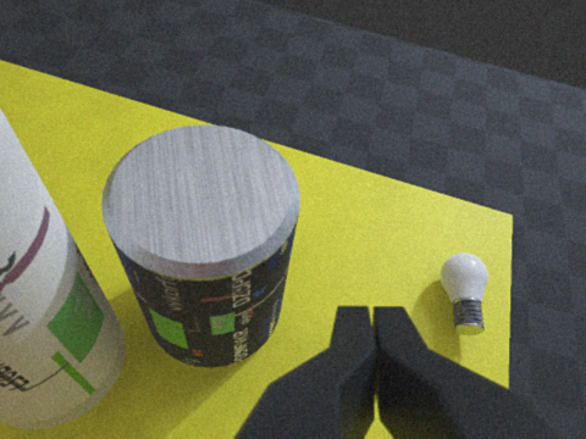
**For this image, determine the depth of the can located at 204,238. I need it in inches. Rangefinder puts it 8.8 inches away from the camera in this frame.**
8.8

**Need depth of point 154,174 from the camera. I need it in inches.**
9.5

